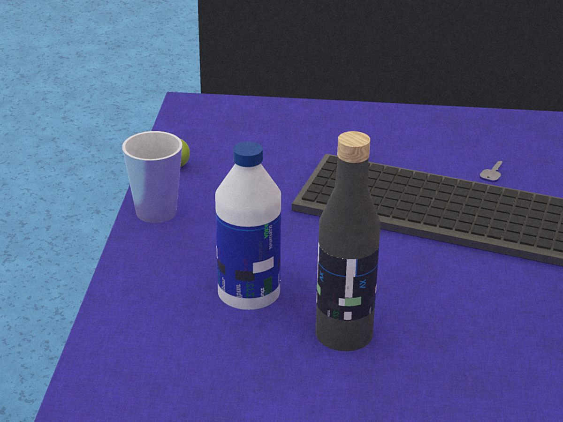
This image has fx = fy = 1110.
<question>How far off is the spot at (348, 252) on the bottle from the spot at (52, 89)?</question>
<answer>2142 millimetres</answer>
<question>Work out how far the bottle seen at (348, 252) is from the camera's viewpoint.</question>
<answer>1067 millimetres</answer>
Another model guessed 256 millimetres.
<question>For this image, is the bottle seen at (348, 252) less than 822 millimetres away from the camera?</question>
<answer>no</answer>
